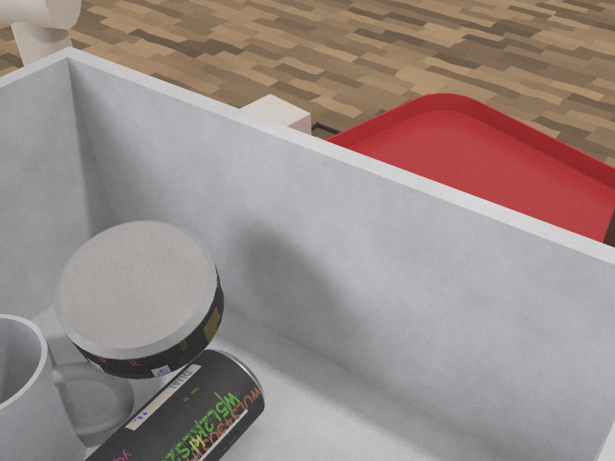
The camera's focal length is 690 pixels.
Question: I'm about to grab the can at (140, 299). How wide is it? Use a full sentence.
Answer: The span of the can at (140, 299) from edge to edge is 8.2 cm.

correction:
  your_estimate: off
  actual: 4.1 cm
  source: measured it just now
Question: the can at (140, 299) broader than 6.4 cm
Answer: no

